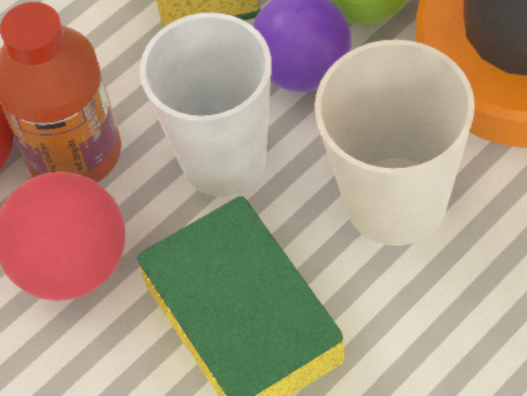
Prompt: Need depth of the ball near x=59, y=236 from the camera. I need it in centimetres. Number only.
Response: 78.2

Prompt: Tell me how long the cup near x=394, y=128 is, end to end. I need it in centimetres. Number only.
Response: 10.9

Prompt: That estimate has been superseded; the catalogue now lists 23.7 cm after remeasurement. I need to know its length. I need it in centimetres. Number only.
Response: 23.7

